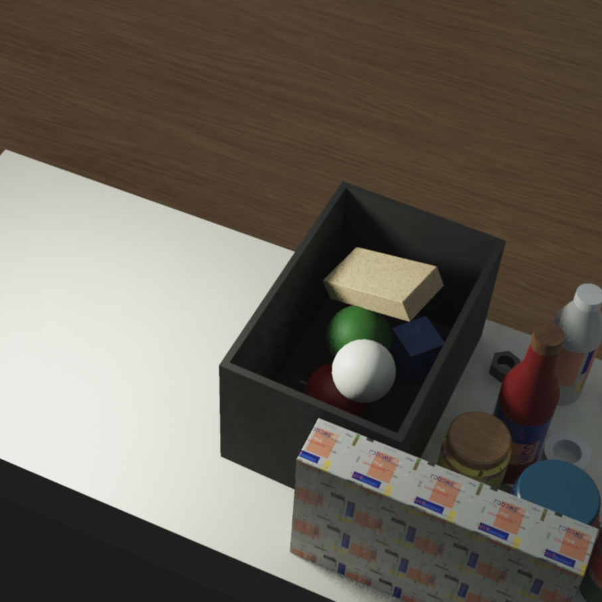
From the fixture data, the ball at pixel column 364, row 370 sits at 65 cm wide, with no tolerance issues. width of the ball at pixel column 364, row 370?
That 65 cm doesn't fit this picture. I'd estimate 65 millimetres.
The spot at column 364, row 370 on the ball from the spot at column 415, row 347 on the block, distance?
168 millimetres
